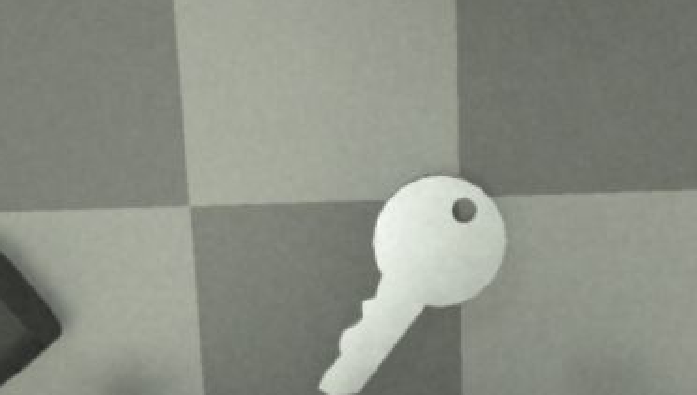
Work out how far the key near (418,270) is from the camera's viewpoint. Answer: 15 centimetres
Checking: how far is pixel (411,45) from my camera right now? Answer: 14.9 centimetres
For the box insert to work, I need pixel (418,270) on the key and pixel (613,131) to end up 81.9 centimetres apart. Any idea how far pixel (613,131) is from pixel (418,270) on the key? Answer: 3.8 centimetres
